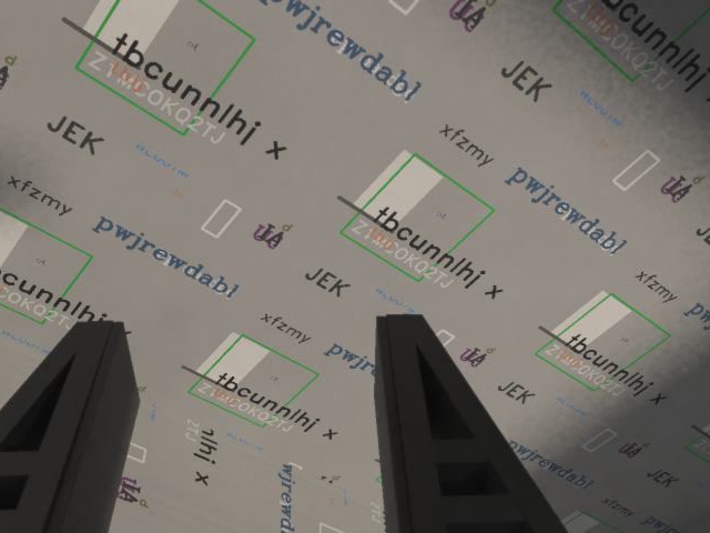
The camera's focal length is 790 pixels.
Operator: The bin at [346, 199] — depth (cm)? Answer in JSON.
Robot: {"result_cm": 14.9}
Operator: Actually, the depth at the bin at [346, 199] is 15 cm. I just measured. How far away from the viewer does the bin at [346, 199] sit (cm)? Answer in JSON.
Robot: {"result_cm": 15}
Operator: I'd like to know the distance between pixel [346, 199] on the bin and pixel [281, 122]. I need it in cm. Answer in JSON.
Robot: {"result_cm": 2}
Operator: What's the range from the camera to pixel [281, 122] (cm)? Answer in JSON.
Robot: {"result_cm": 13.9}
